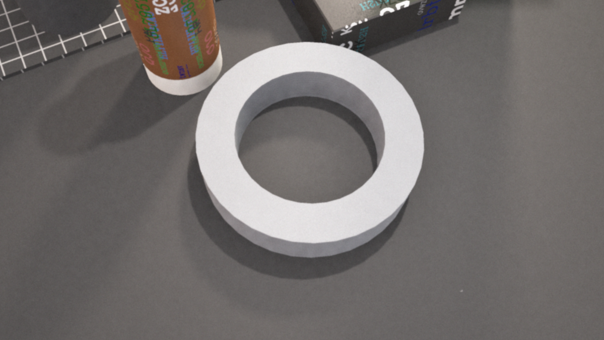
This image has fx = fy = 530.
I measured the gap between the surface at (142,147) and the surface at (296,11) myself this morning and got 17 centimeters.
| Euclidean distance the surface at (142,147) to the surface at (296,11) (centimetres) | 17 |
